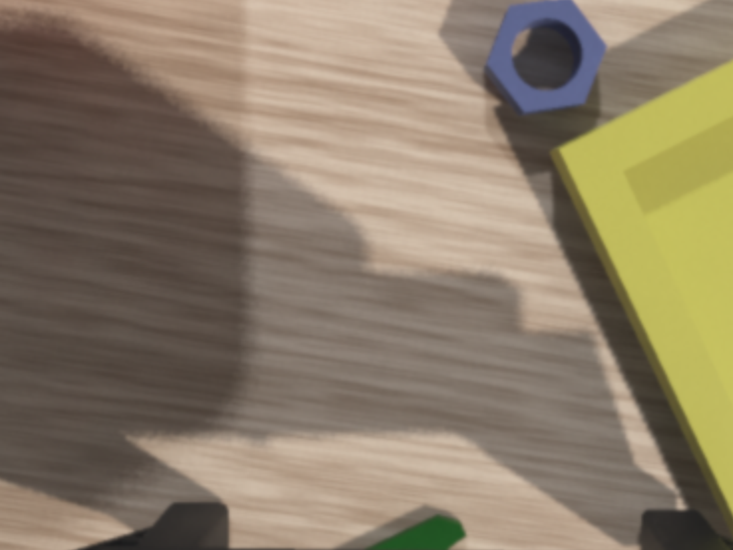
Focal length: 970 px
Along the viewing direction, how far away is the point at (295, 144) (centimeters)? Depth: 15.7cm.
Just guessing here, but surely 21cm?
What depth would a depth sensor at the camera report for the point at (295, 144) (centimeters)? Looks like 15.7cm.
